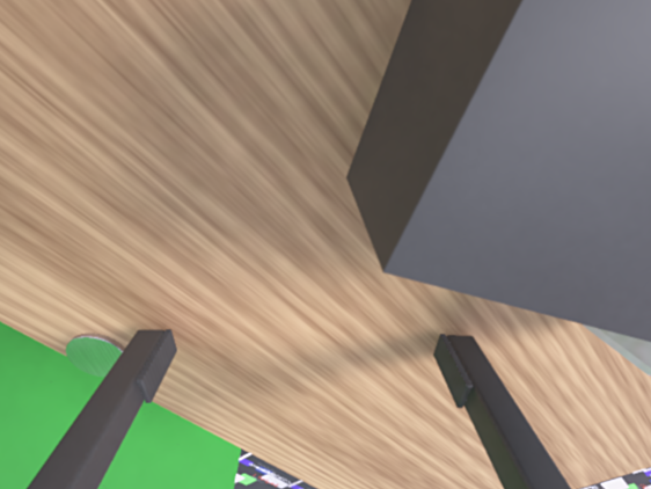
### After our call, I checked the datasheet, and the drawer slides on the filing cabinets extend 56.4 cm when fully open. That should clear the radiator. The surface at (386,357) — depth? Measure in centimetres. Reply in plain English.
I'd estimate 11.2 cm.

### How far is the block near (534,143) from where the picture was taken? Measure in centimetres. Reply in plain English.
Maybe 3.1 cm.

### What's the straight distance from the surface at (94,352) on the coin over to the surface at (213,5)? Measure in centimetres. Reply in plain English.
Close to 11.6 cm.

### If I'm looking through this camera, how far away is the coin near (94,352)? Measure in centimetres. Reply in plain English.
About 10.1 cm.

